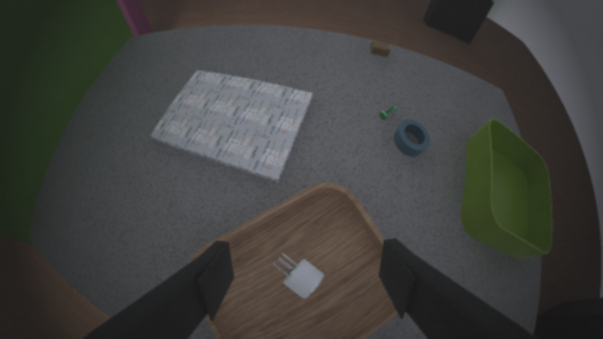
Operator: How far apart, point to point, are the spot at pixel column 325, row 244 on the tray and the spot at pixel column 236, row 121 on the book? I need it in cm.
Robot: 18 cm
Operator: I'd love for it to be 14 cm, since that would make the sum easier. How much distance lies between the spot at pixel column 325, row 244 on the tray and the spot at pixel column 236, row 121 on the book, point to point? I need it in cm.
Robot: 18 cm
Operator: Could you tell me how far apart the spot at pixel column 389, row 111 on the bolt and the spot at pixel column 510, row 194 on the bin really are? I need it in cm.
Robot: 26 cm
